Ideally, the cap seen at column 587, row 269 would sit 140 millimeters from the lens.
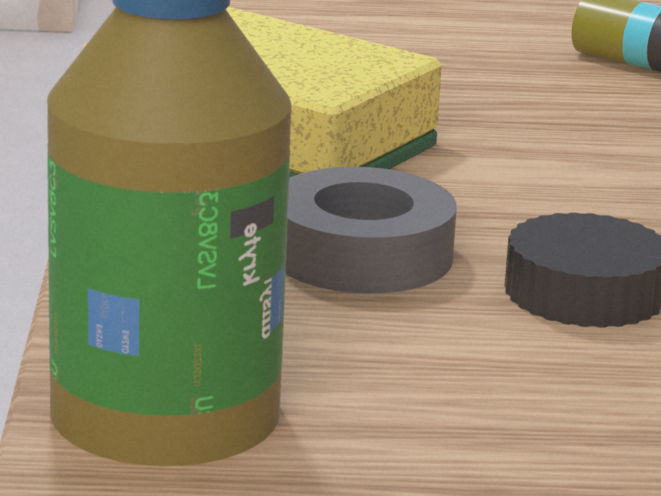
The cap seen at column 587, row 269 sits 652 millimeters from the camera.
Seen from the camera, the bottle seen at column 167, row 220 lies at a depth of 537 millimeters.
